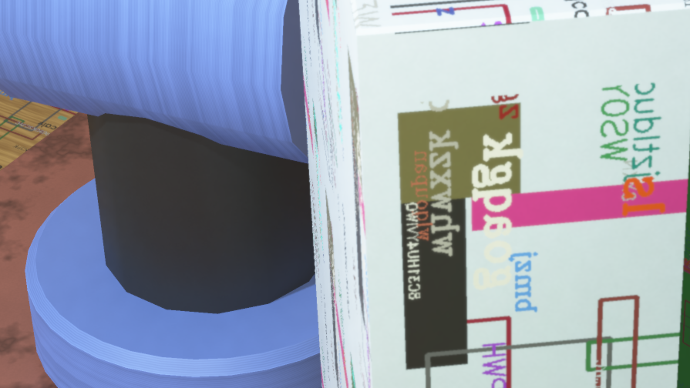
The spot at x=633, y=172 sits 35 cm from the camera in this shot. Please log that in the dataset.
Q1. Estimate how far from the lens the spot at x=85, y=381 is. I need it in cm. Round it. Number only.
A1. 64

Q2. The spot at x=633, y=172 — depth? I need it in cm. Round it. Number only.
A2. 35

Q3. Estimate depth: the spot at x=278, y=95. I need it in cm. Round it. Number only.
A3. 57

